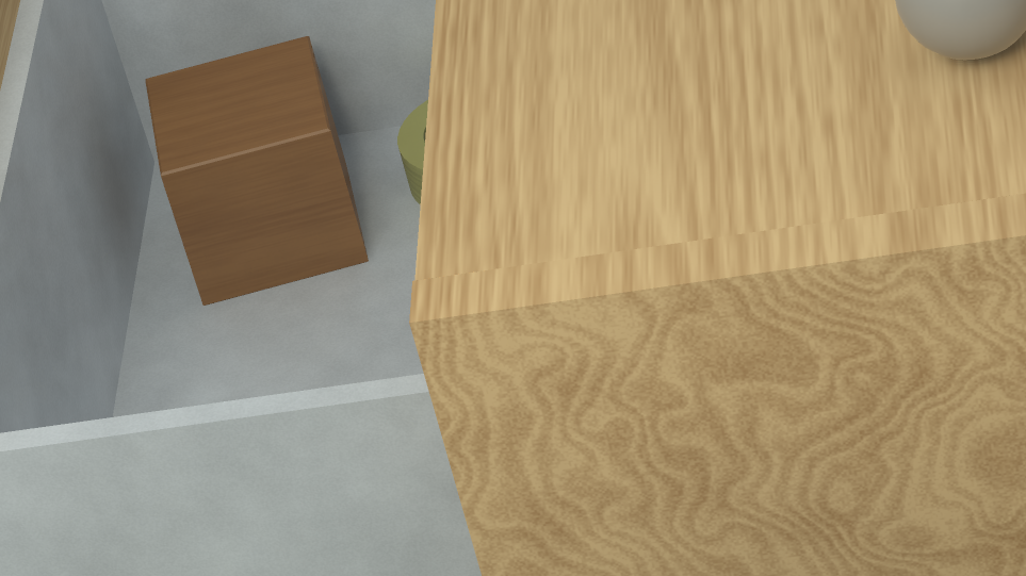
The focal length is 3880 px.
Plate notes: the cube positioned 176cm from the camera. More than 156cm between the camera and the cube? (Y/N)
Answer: Y
